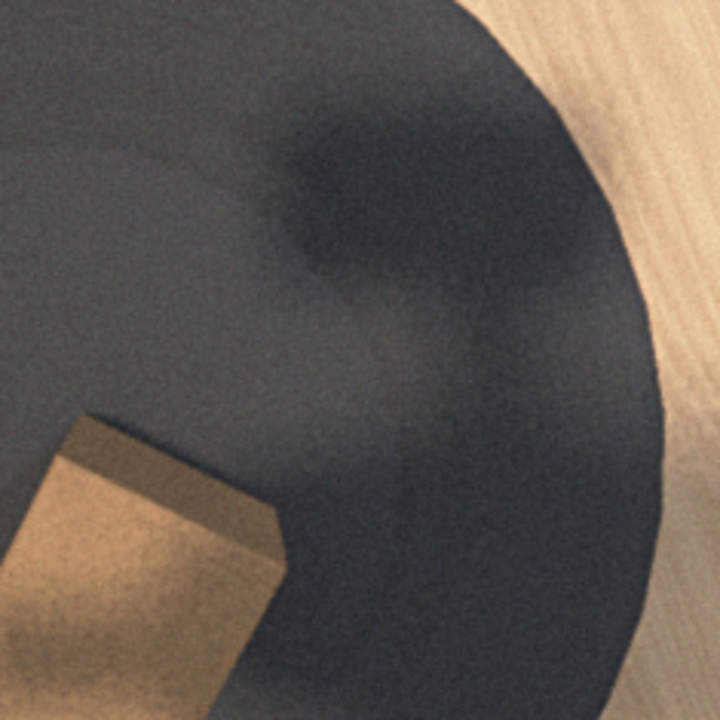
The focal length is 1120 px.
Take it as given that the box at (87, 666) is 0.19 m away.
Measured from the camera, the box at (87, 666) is 0.19 m away.
